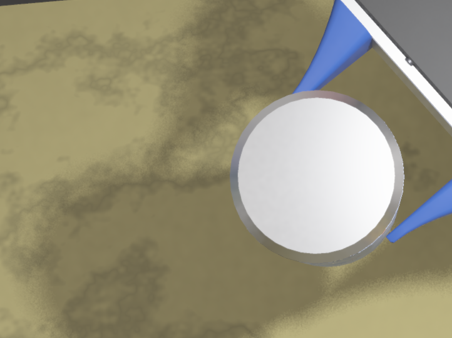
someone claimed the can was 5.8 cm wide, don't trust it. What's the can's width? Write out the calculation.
Distance ≈ 44.0 cm
Edge pixels: (233, 154), (400, 199)
Span in the image = √((400 - 233)² + (199 - 154)²) = 173 px
Focal length ≈ 1040 px
Real span = distance × span in the image / focal length = 44.0 × 173 / 1040 = 7.3 cm
